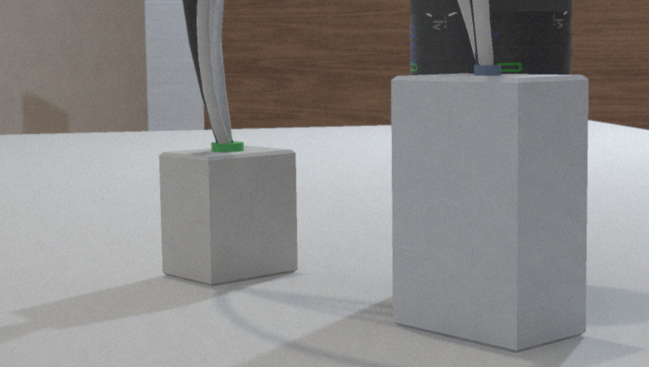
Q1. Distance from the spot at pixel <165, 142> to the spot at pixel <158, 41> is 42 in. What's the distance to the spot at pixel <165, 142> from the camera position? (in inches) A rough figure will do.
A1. Depth: 57 in.

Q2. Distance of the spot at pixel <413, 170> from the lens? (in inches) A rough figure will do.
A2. Depth: 19 in.

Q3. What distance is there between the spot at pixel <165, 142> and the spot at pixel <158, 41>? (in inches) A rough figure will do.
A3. Straight line: 42 in.

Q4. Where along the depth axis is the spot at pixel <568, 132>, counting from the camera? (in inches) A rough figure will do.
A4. The depth is 18 in.

